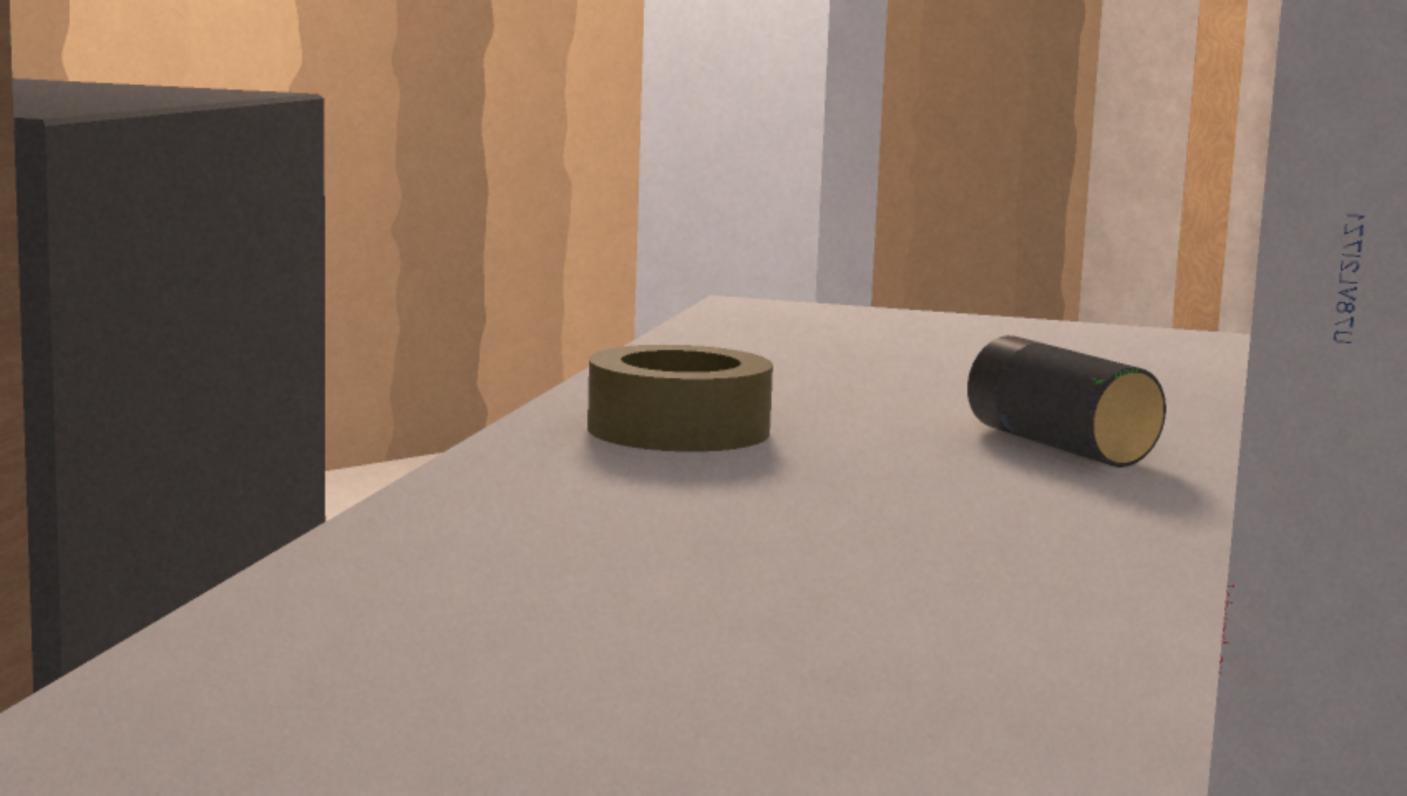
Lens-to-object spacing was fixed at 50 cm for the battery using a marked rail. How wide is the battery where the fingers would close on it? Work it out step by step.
Depth = 50.0 cm (your figure)
Edges: (1054, 447), (1078, 352)
Size in pixels = √((1078 − 1054)² + (447 − 352)²) = 98 px
Focal length ≈ 1960 px
Physical size = depth × size in pixels ÷ focal length = 50.0 × 98 ÷ 1960 = 2.5 cm
